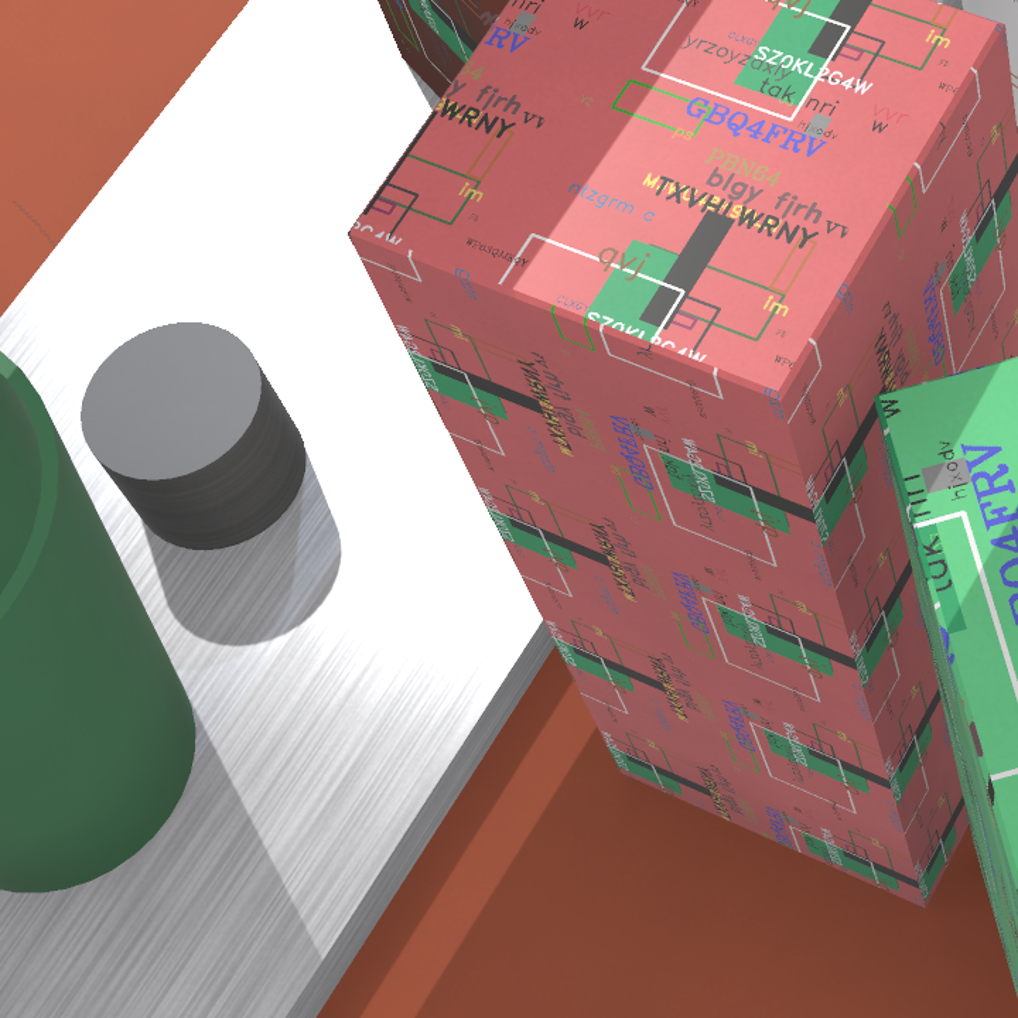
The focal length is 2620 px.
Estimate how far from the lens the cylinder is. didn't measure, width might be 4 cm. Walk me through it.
Actual size ≈ 3.8 cm
Edge pixels: (118, 487), (270, 385)
Size in the image = √((270 − 118)² + (487 − 385)²) = 183 px
Depth = focal length × actual size ÷ size in the image = 2620 × 3.8 ÷ 183 = 54.4 cm
